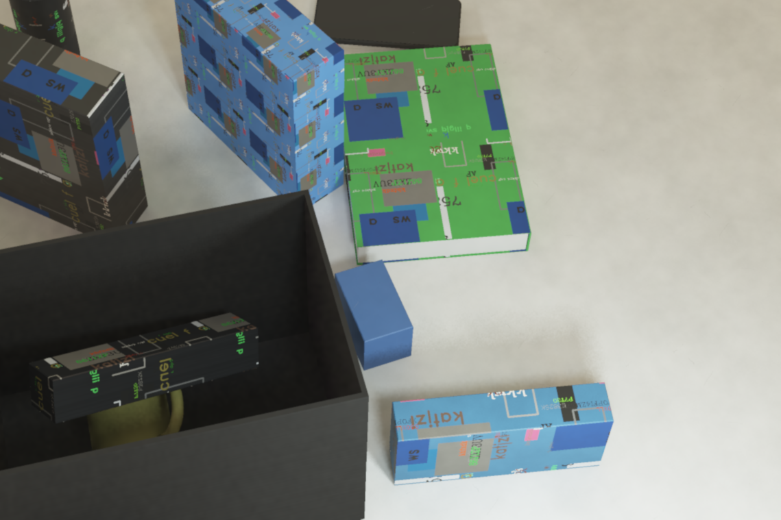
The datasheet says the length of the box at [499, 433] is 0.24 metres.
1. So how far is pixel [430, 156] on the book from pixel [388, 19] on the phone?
0.27 metres
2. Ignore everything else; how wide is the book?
0.22 metres
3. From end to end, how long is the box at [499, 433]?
0.24 metres
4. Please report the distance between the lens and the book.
1.85 metres
